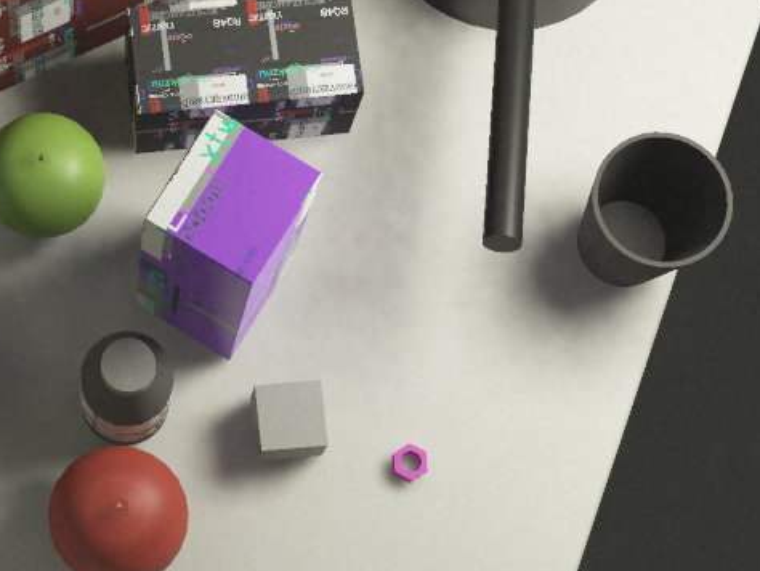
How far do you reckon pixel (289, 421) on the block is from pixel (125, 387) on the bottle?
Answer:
12 centimeters
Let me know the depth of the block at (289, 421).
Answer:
132 centimeters
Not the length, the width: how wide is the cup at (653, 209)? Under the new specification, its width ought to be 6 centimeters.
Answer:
9 centimeters
